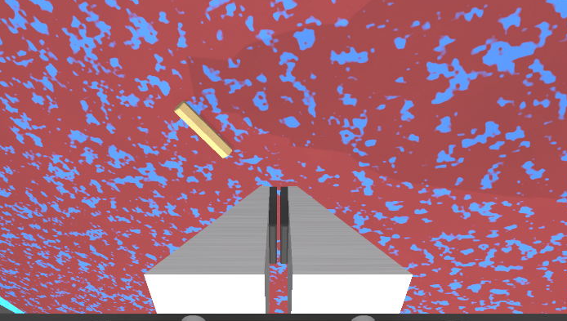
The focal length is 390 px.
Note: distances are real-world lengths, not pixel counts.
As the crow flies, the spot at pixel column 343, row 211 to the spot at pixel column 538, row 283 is 4.8 inches.
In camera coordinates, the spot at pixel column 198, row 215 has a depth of 9.8 inches.
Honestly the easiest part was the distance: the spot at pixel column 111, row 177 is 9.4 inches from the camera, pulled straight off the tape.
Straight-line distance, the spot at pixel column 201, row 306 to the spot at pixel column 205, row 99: 4.6 inches.
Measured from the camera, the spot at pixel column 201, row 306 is 3.3 inches away.
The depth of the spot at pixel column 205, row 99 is 7.2 inches.
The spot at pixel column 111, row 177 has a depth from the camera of 9.4 inches.
